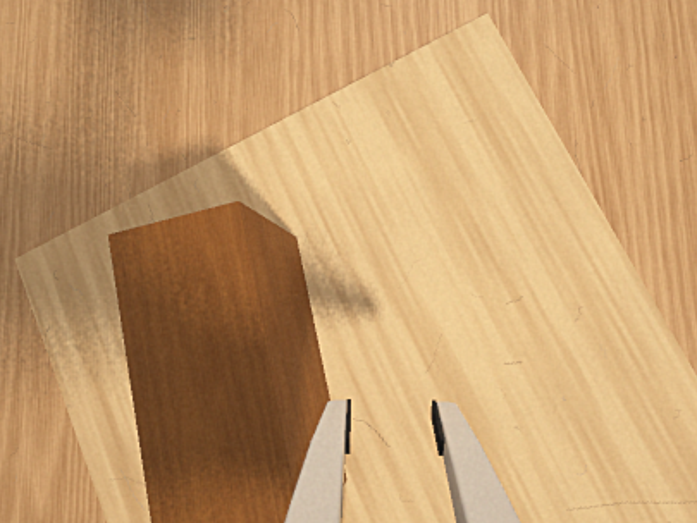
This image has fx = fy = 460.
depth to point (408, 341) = 19.4 centimetres.
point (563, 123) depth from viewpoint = 19.5 centimetres.
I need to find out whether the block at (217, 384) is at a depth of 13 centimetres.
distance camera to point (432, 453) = 18.7 centimetres.
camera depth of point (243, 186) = 21.4 centimetres.
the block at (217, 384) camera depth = 13.5 centimetres.
